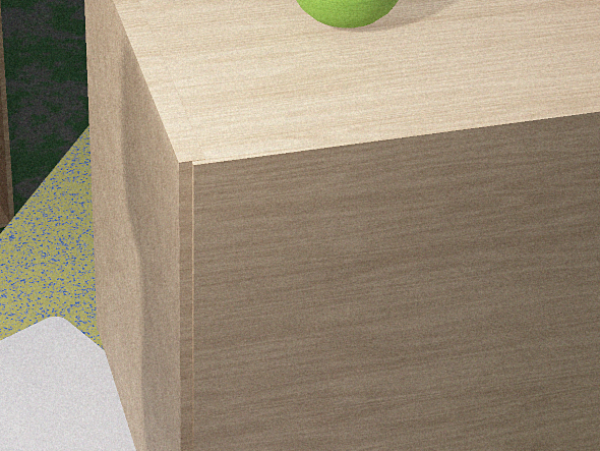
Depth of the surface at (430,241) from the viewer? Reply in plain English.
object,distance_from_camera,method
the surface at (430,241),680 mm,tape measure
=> Measured from the camera, the surface at (430,241) is 680 mm away.
